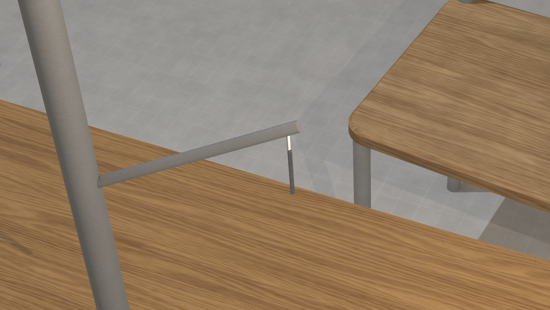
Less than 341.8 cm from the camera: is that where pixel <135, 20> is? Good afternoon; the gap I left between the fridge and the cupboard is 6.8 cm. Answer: yes
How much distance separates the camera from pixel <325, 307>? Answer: 110.5 cm
